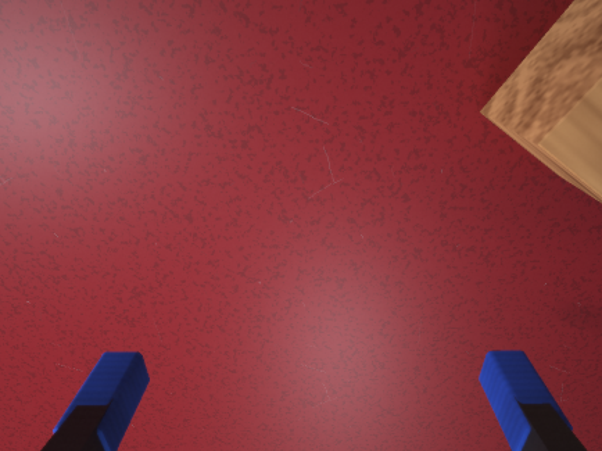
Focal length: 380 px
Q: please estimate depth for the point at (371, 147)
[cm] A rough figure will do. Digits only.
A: 17
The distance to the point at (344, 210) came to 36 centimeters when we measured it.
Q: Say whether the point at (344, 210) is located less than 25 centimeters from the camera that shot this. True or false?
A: false
